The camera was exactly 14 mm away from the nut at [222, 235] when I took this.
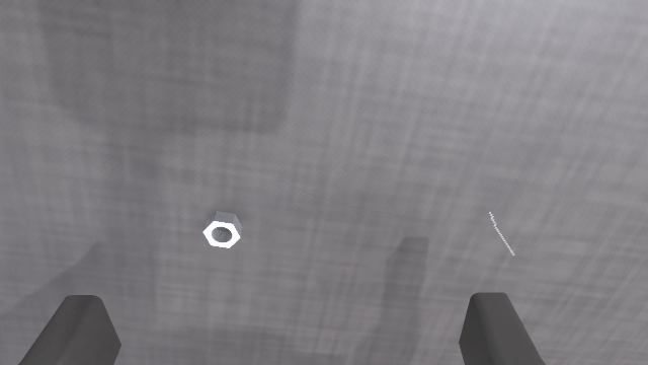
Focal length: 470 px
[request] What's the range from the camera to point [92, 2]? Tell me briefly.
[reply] 10.7cm from the camera.
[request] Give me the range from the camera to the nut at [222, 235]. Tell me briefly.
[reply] That 14 mm doesn't fit this picture. I'd estimate 14.5cm.
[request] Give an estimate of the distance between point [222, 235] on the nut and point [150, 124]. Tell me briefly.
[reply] About 4cm apart.
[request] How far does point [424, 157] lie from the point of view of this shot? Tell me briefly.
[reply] About 13.3cm from the camera.
